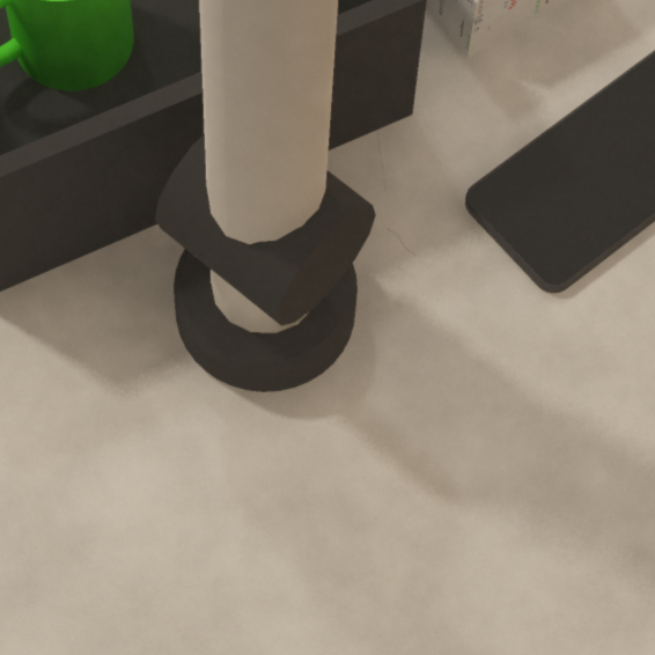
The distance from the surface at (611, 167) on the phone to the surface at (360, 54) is 16.3 cm.
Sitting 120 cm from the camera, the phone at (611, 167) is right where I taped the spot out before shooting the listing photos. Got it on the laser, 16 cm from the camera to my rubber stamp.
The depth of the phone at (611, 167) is 120 cm.
